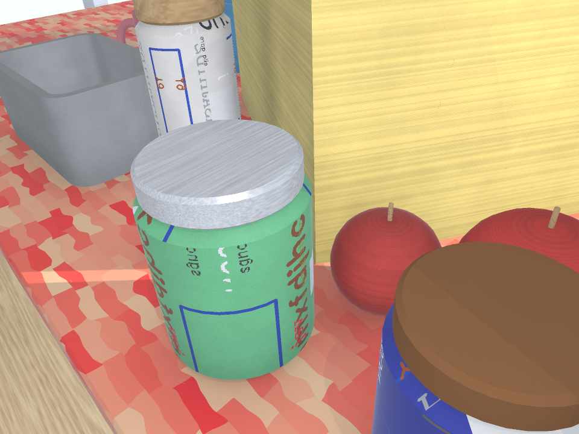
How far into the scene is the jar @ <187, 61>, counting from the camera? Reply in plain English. Roughly 305 mm.
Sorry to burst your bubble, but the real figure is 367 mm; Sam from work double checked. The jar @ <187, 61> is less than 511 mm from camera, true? yes
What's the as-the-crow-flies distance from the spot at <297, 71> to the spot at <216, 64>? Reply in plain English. I get 94 mm.
